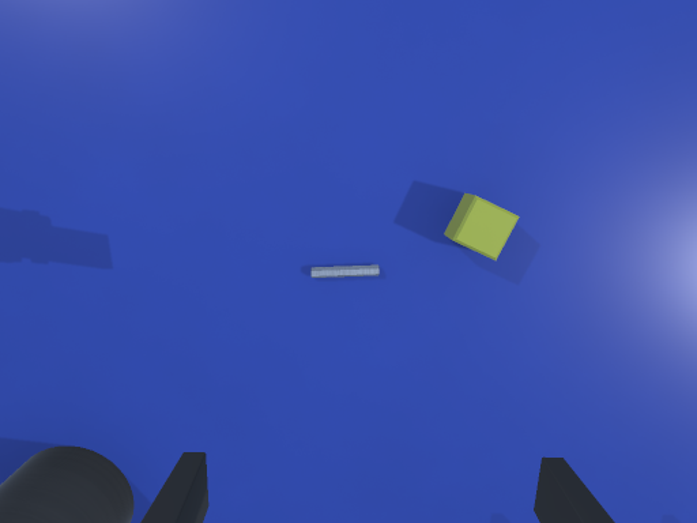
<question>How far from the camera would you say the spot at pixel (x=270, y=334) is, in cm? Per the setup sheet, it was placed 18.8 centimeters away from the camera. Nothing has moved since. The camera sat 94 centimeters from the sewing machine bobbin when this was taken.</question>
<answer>18.8 centimeters</answer>
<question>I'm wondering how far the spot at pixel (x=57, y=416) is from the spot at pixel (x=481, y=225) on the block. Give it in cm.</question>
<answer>18.3 centimeters</answer>
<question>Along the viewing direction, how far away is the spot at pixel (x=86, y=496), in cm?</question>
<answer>17.9 centimeters</answer>
